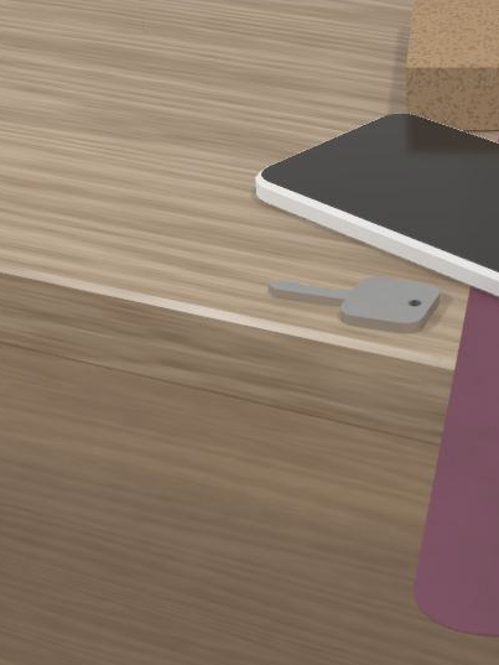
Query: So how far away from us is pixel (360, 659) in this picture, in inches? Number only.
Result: 56.5
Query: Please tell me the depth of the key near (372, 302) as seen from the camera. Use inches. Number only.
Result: 22.8
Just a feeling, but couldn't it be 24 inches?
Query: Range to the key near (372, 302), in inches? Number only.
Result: 22.8
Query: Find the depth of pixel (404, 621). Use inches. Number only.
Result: 57.9
